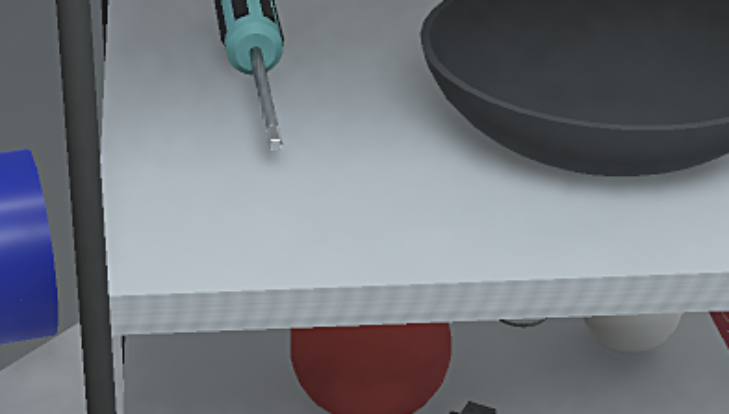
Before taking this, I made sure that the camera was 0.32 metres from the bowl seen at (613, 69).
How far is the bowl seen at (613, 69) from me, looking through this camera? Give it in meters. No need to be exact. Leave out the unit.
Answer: 0.32
